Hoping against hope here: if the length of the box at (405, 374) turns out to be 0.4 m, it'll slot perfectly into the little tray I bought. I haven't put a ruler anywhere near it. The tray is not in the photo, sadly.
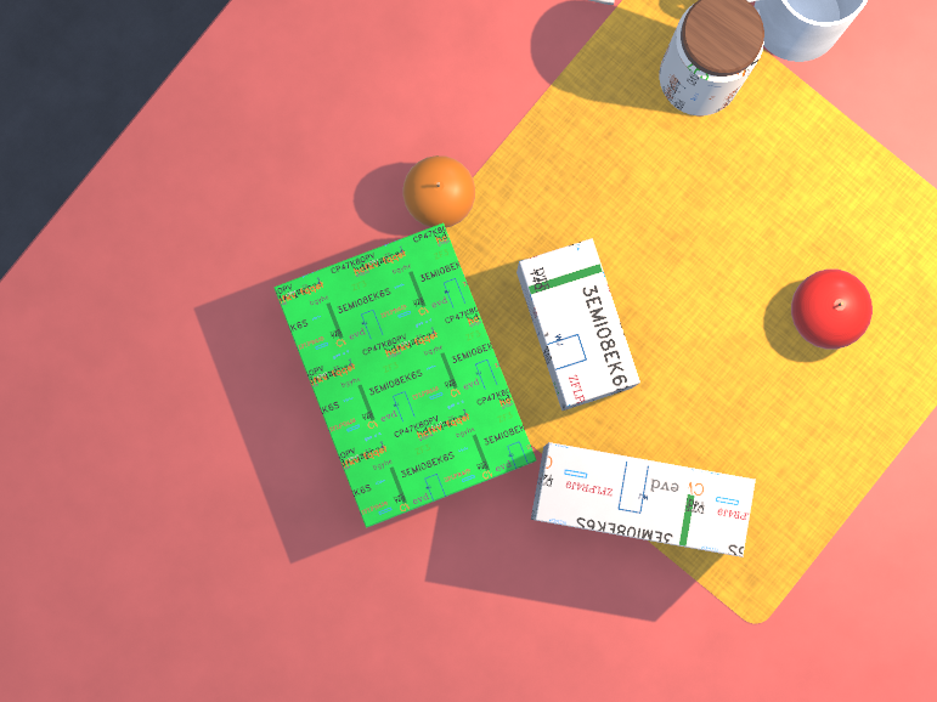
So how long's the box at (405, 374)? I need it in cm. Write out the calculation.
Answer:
Depth ≈ 136.6 cm
Edges: (358, 255), (451, 494)
Size in the image = √((451 − 358)² + (494 − 255)²) = 256 px
Focal length ≈ 1690 px
True size = depth × size in the image ÷ focal length = 136.6 × 256 ÷ 1690 = 20.7 cm
